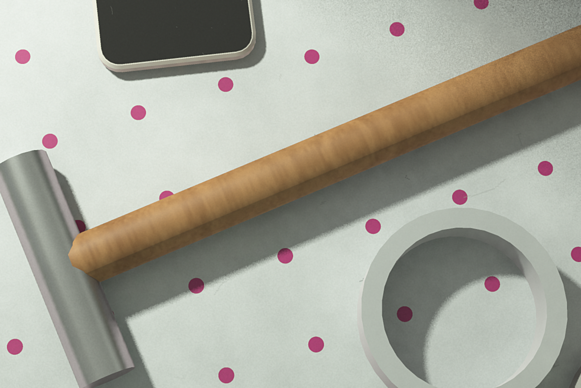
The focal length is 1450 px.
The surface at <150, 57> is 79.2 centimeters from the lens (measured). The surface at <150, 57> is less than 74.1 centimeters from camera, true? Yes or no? No
